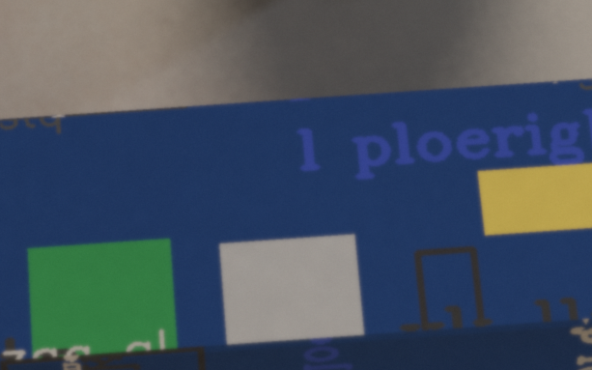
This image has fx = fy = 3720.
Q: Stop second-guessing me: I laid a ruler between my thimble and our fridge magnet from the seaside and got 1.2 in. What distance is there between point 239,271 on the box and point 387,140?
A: 1.4 in
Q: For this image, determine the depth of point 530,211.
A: 24.3 in
